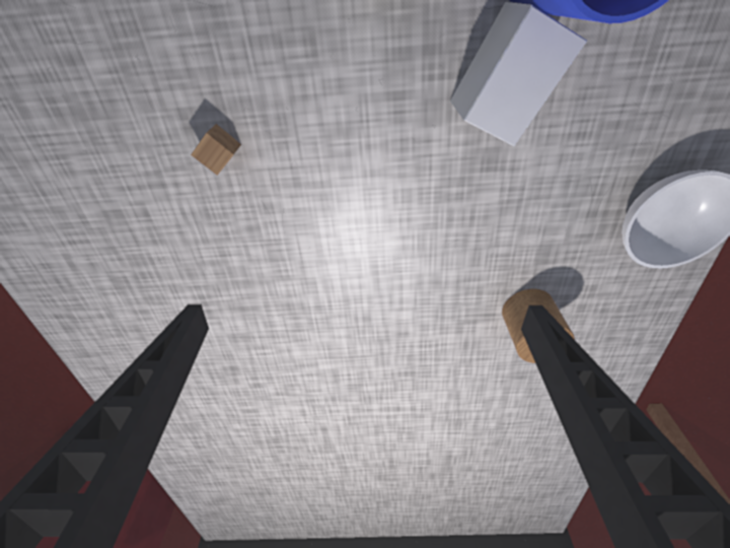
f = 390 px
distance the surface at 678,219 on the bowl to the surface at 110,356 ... 653 mm
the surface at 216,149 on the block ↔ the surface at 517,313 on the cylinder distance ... 327 mm
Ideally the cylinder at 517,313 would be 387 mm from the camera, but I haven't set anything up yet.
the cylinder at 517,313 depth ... 409 mm
